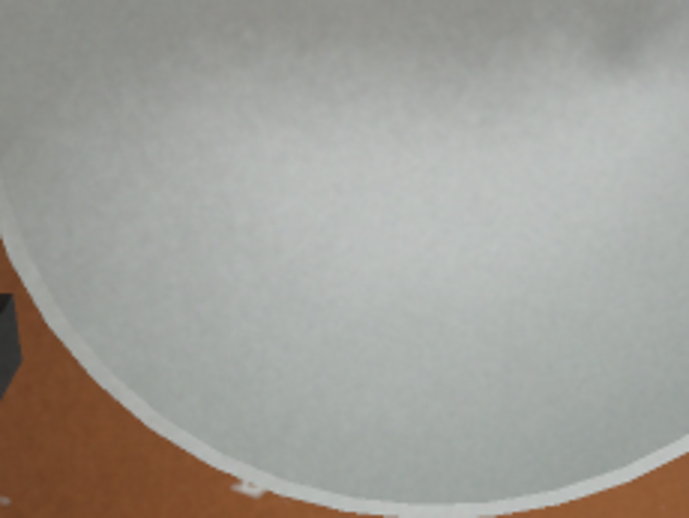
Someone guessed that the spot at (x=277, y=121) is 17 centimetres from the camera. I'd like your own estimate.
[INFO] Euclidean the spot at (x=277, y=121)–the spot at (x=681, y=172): 7.1 centimetres
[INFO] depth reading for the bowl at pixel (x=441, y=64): 18.2 centimetres
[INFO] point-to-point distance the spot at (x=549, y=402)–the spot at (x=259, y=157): 6.7 centimetres
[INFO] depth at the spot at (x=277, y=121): 18.8 centimetres
